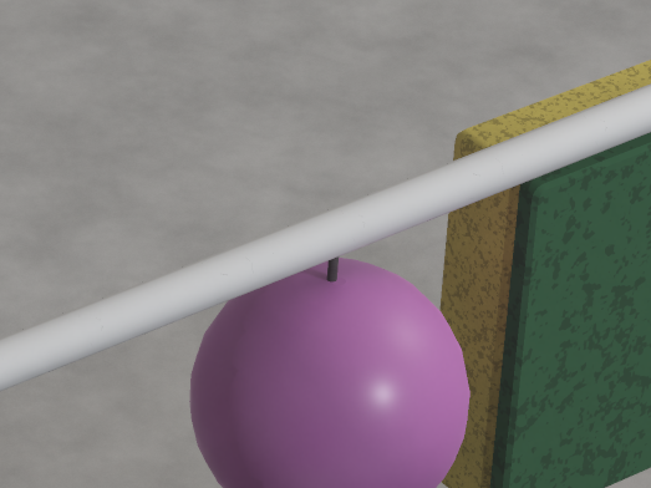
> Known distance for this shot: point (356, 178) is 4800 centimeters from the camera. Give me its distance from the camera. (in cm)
It looks closer to 265.9 centimeters, so I'd double-check that 4800 centimeters.
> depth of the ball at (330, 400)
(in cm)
84.2 centimeters
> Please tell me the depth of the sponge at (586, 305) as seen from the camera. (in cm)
91.5 centimeters
